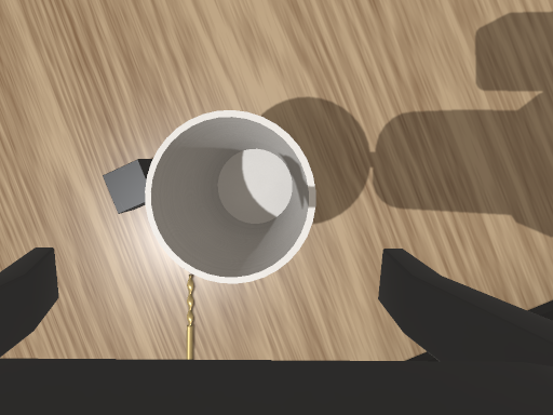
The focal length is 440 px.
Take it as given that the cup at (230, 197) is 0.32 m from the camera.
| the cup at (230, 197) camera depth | 0.32 m |
